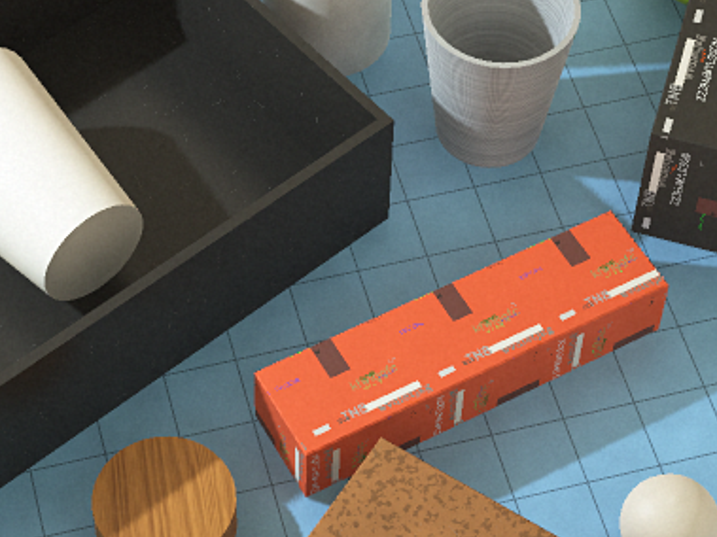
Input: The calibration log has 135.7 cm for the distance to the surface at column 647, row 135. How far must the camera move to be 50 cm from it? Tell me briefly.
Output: It works out to 85.7 cm.
